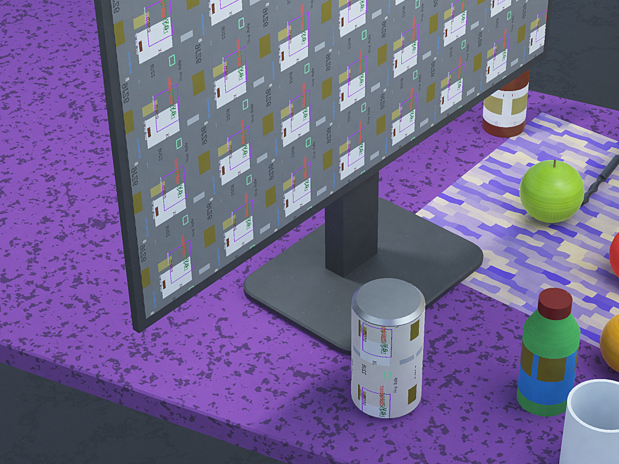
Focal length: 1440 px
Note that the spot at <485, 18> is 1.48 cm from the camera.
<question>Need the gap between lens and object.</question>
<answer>I think there's been a mix-up: it looks like 1.48 m, not 1.48 cm.</answer>
